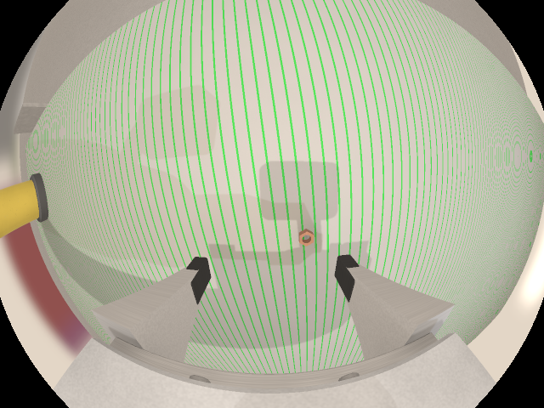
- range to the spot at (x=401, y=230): 5 inches
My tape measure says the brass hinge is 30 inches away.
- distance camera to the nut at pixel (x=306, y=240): 5 inches
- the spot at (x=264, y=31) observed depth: 3 inches
